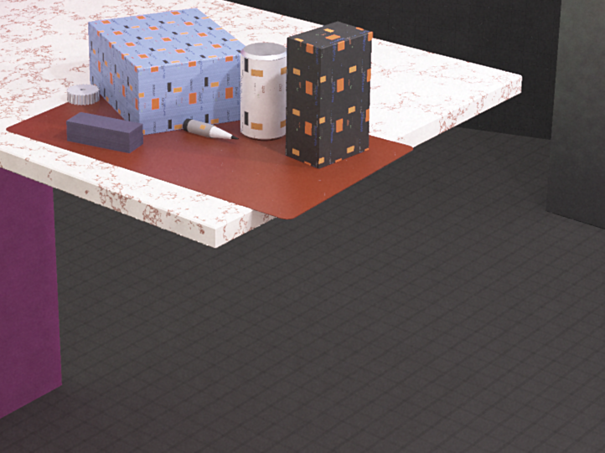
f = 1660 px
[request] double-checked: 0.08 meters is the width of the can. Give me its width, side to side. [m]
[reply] 0.08 meters
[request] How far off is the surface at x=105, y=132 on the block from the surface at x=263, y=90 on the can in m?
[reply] 0.29 meters
